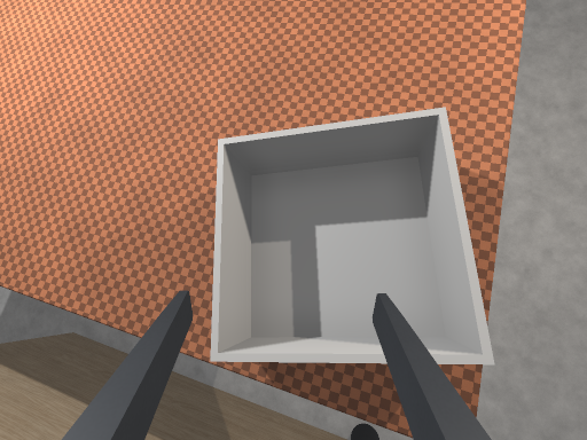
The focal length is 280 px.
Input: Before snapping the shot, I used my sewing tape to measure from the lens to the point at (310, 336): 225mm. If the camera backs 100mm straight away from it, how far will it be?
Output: 325mm.
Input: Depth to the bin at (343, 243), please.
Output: About 237mm.
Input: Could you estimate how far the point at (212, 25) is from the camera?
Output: About 327mm.
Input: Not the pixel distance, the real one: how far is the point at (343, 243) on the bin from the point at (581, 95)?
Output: About 962mm.
